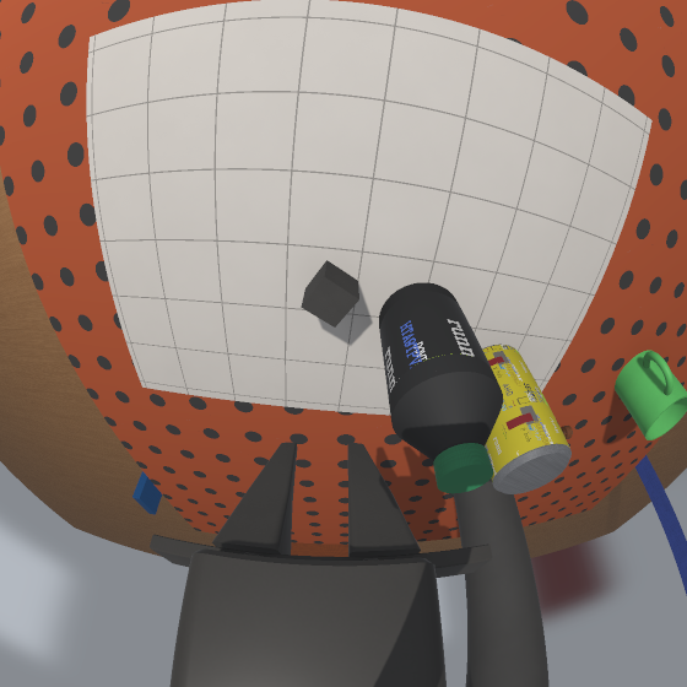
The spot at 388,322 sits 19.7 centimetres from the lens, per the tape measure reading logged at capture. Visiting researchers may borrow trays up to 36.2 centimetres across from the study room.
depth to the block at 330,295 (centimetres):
18.5
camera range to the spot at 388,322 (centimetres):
19.7
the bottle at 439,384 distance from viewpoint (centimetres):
13.8
